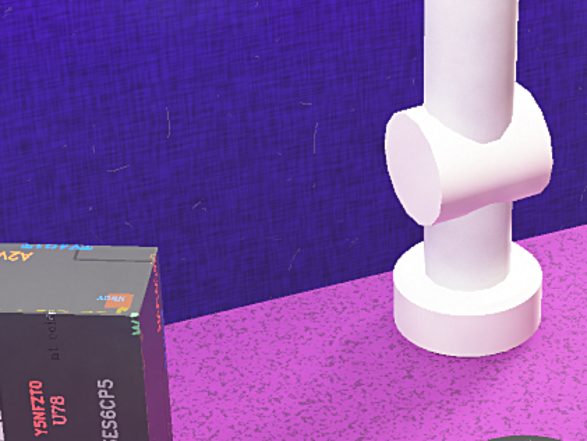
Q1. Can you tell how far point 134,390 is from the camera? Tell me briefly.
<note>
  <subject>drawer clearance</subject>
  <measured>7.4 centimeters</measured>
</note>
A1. About 107.9 centimeters.

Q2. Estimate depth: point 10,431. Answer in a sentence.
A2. It's about 109.9 centimeters away.

